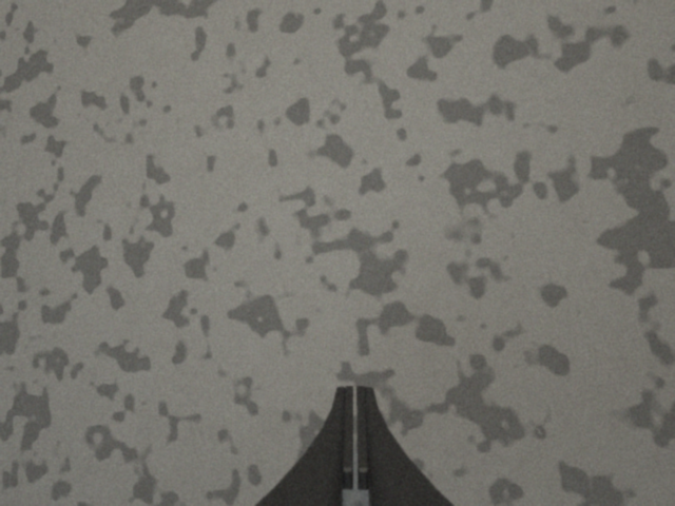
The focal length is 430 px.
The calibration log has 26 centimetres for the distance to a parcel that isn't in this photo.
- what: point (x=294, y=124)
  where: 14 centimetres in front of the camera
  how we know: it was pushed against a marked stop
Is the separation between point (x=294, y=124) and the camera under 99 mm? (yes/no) no
